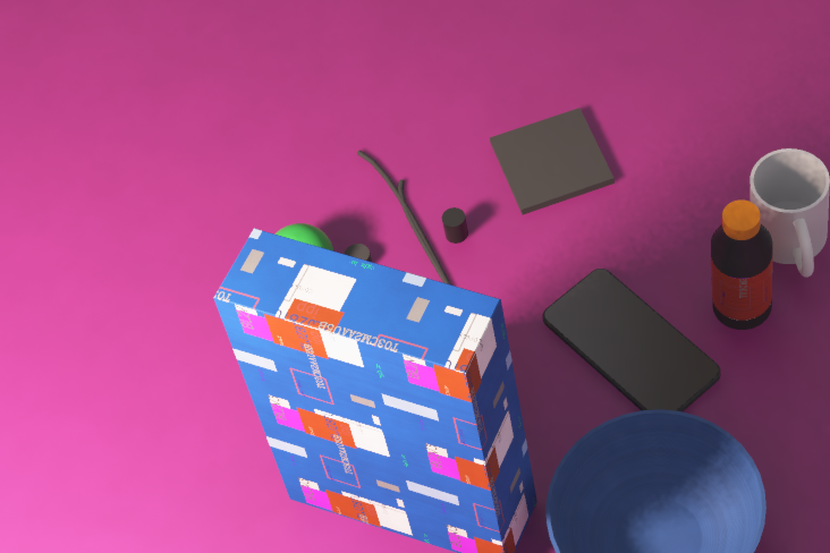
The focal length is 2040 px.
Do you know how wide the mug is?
0.06 metres.

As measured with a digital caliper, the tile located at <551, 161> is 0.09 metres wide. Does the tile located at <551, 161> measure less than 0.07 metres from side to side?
No.

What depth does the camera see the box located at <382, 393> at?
1.48 metres.

